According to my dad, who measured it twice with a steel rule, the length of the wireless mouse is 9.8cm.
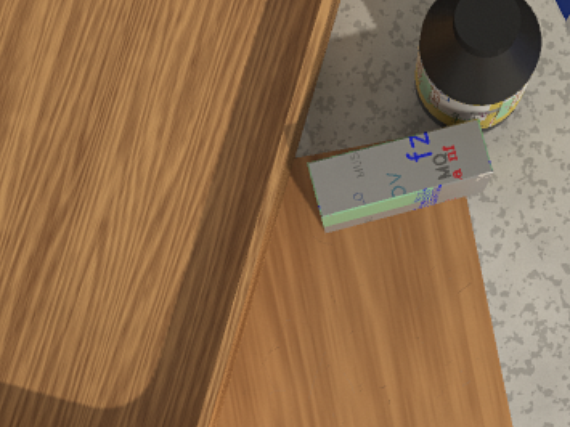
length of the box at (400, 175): 8.5cm
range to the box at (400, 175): 75.4cm
